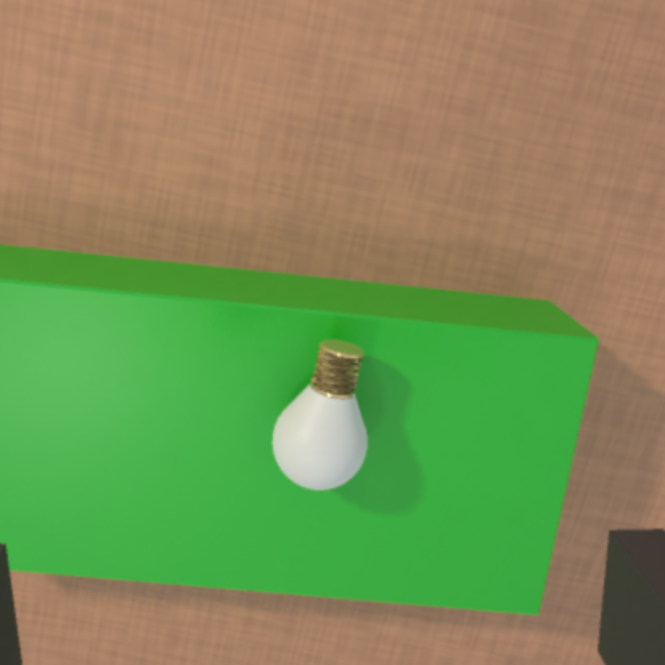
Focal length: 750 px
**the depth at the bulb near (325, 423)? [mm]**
189 millimetres

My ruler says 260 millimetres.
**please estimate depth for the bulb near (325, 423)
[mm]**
260 millimetres

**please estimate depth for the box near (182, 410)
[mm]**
288 millimetres

